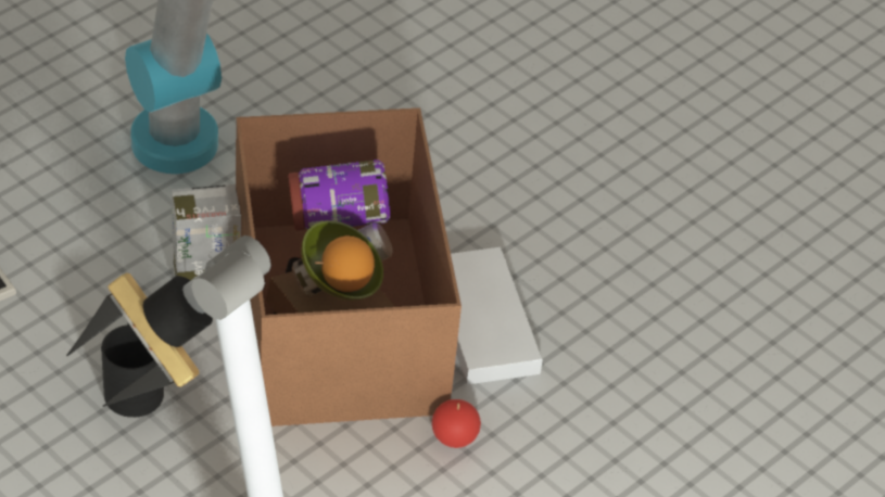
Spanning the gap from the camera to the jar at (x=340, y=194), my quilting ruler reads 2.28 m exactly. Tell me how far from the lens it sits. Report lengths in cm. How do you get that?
Depth = 228.0 cm, as given
No estimate is needed, so the answer is 228.0 cm.
